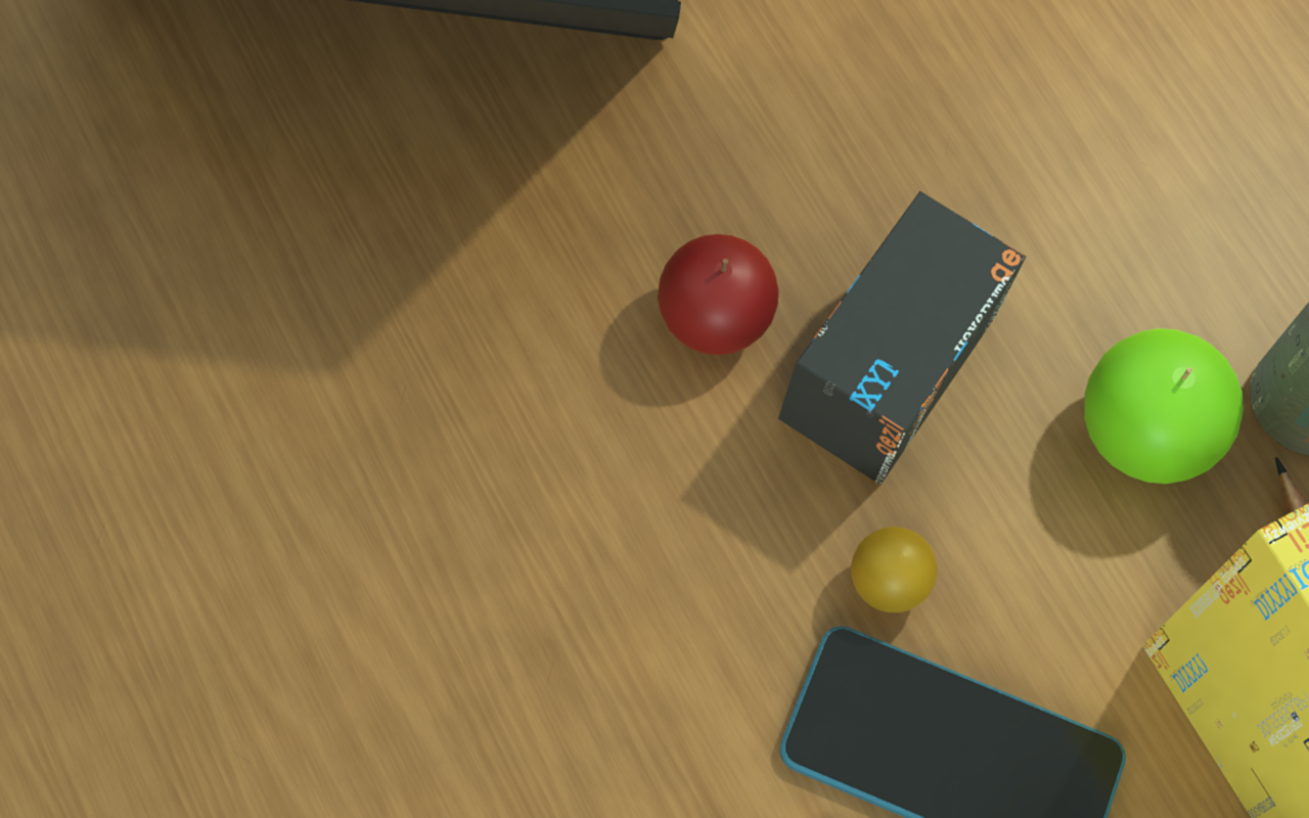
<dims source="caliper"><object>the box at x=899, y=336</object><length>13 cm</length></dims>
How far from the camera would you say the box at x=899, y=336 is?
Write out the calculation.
Real span ≈ 13.0 cm (your figure)
Edge pixels: (822, 446), (974, 224)
Span in the image = √((974 − 822)² + (446 − 224)²) = 269 px
Focal length ≈ 2130 px
Depth = focal length × real span / span in the image = 2130 × 13.0 / 269 = 102.9 cm
